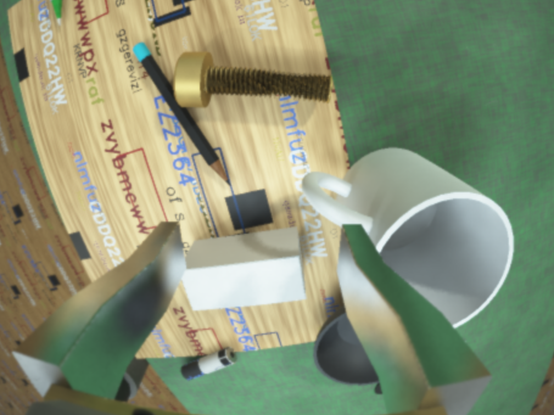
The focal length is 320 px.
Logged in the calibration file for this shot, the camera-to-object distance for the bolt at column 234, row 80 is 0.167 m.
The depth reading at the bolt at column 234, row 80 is 0.167 m.
